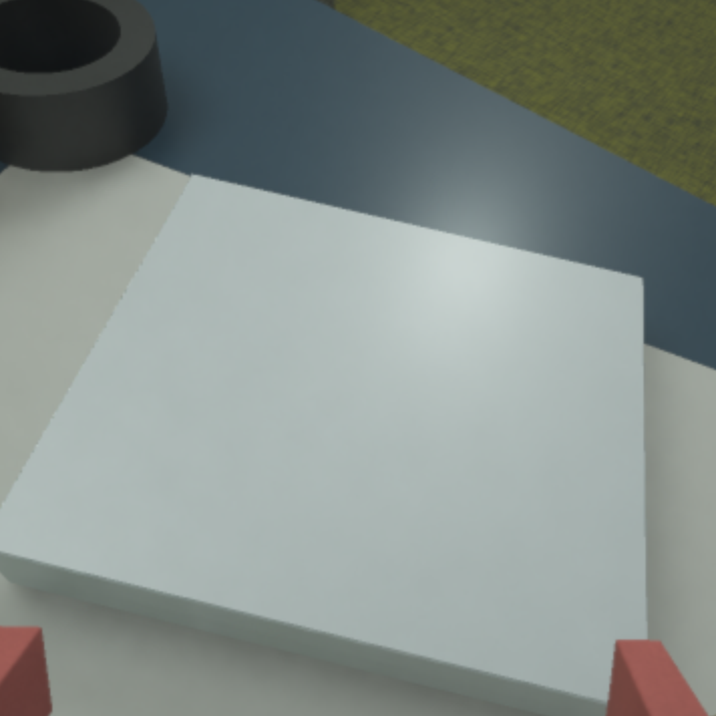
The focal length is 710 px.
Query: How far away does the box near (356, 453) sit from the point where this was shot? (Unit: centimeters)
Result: Close to 26.7 centimetres.
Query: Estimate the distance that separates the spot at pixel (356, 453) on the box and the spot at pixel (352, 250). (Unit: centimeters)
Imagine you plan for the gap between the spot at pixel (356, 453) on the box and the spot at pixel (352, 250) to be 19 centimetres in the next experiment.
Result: Estimated: 10.5 centimetres.
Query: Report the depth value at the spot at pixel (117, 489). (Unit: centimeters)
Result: 25.2 centimetres.
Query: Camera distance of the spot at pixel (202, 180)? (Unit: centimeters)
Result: 34.6 centimetres from the camera.
